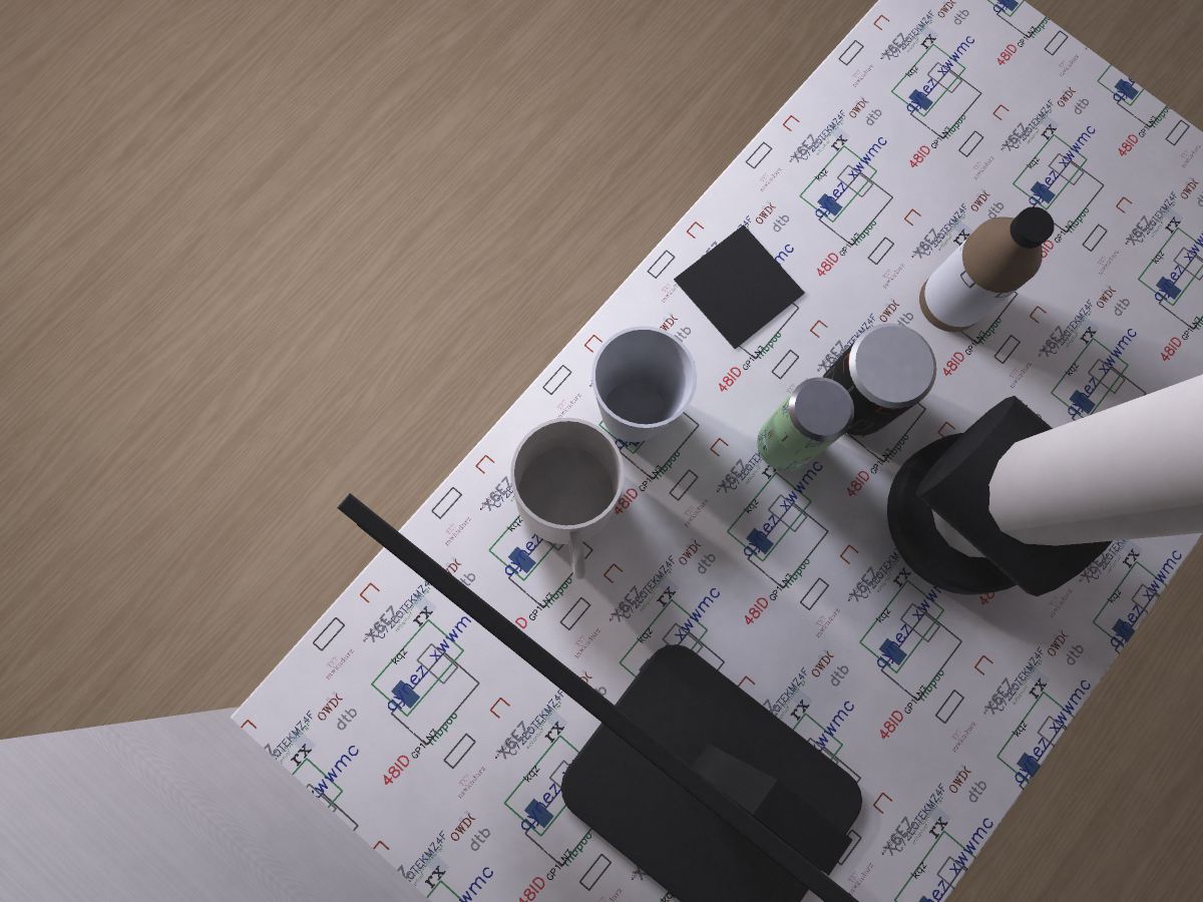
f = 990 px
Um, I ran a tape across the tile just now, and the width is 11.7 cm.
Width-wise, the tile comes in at 11.7 cm.
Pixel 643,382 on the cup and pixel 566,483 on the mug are 15.8 cm apart.
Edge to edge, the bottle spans 8 cm.
